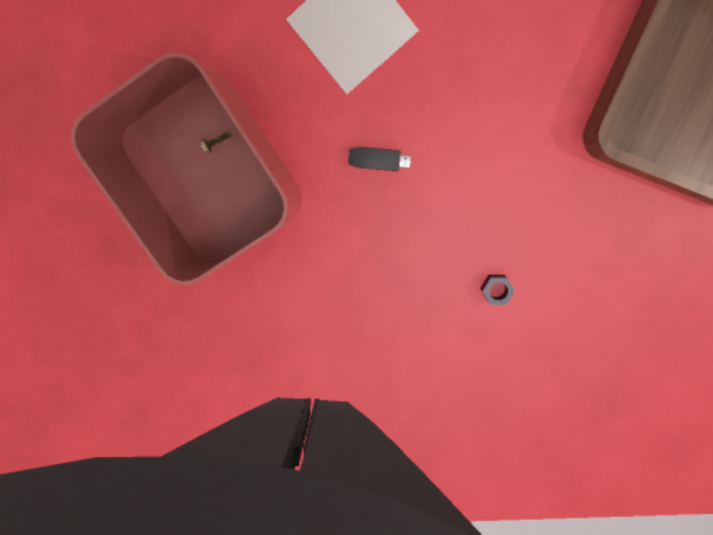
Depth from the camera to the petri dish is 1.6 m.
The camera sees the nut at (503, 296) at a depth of 0.373 m.
